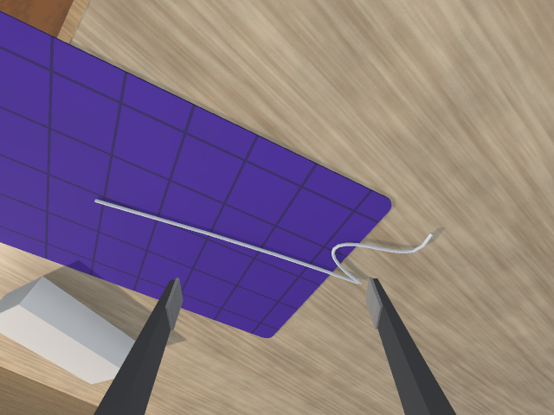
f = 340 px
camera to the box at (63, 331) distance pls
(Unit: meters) approx. 0.451 m
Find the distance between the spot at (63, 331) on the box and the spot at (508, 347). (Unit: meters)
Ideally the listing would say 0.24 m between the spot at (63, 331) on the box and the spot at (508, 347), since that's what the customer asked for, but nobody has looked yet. approx. 0.572 m
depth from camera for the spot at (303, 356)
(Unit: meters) approx. 0.506 m
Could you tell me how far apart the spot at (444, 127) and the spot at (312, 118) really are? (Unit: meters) approx. 0.103 m
